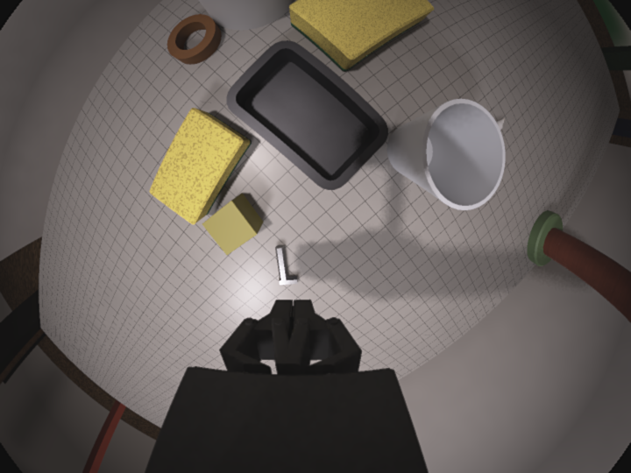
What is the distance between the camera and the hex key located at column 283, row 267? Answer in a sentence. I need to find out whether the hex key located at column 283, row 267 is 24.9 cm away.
The distance between the lens and the hex key located at column 283, row 267 is 23.4 cm.

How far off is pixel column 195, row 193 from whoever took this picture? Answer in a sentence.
The range from the camera to pixel column 195, row 193 is 17.5 cm.

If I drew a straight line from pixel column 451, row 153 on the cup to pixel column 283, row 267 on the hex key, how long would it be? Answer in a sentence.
Measured point to point, pixel column 451, row 153 on the cup and pixel column 283, row 267 on the hex key are 19.5 cm apart.

